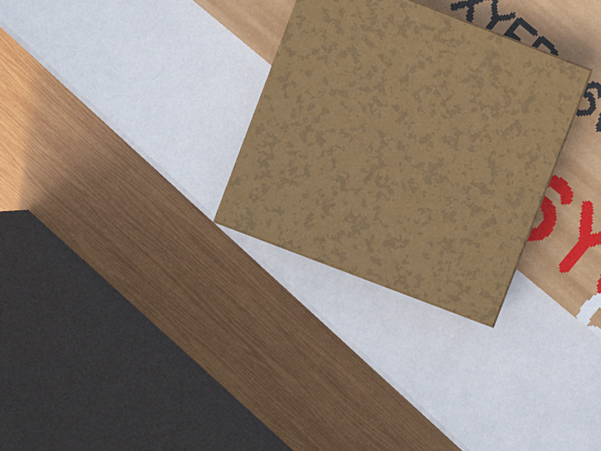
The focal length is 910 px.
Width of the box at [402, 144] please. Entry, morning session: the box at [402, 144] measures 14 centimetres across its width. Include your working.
True size = 14.0 cm (from the question)
So the width is 14.0 cm.
